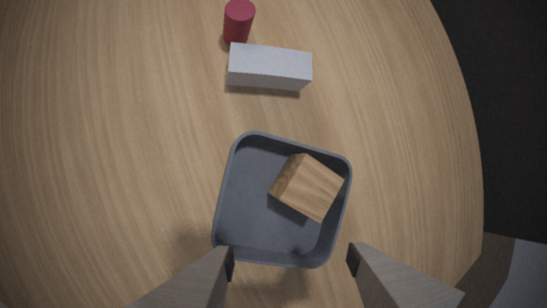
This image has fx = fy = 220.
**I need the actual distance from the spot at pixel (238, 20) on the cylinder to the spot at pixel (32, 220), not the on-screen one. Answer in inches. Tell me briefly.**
Somewhere around 12.5 inches.

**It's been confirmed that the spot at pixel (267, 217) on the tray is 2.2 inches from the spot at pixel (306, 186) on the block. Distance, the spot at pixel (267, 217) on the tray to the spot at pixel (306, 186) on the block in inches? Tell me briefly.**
It comes to 2.2 inches.

